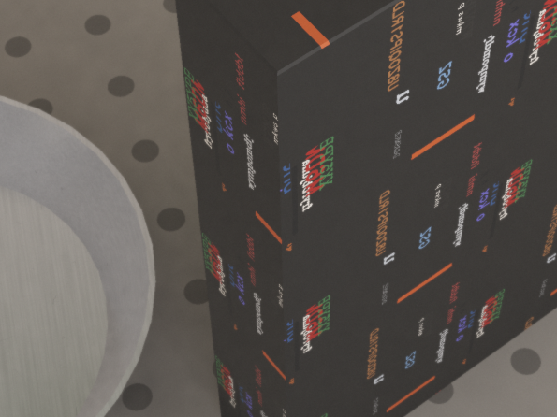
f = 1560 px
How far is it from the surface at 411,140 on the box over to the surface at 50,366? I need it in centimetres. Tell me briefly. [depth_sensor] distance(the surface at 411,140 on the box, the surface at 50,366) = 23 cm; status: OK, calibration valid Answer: 23 centimetres
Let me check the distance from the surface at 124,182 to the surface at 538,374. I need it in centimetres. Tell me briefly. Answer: 17.9 centimetres
